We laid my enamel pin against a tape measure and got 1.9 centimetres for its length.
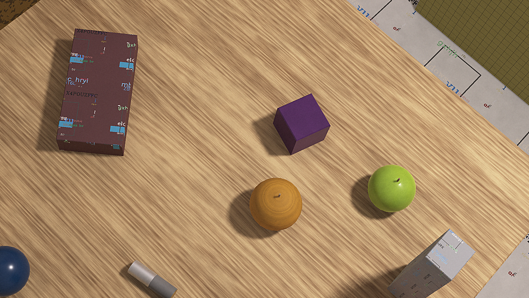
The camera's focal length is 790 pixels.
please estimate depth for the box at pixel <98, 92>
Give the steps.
True size ≈ 18.5 cm
Opposite edges: (89, 152), (105, 31)
Apparent size = √((105 − 89)² + (152 − 31)²) = 122 px
Distance from the camera = focal length × true size ÷ apparent size = 790 × 18.5 ÷ 122 = 119.8 cm
